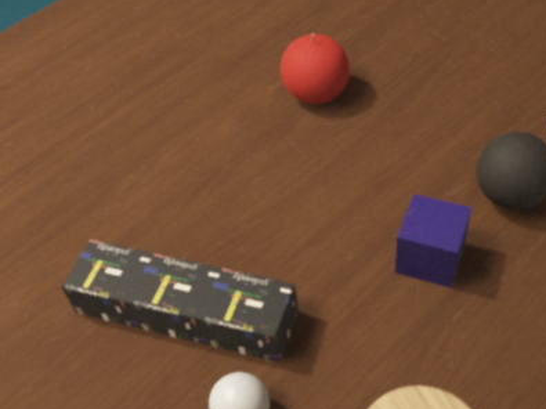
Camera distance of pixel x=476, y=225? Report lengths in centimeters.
62.7 cm.
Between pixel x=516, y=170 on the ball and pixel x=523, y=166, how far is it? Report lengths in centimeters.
0.6 cm.
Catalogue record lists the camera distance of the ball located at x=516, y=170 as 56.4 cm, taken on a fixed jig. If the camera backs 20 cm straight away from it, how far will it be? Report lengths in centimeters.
76.4 cm.
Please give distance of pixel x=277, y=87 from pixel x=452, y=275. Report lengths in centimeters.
28.7 cm.
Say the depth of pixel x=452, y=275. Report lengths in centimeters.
55.1 cm.
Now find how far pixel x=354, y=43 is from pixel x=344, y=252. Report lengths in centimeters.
27.6 cm.
